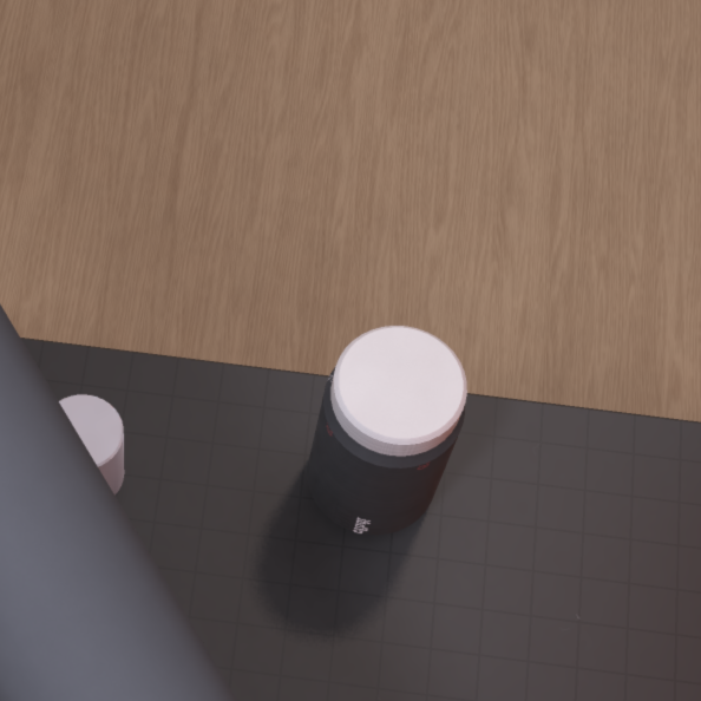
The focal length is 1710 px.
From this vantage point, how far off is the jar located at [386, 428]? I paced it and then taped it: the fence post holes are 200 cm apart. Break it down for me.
Real size ≈ 5.8 cm
Endpoints: (321, 404), (448, 455)
Size in the image = √((448 - 321)² + (455 - 404)²) = 137 px
Distance = focal length · real size / size in the image = 1710 · 5.8 / 137 = 72.4 cm
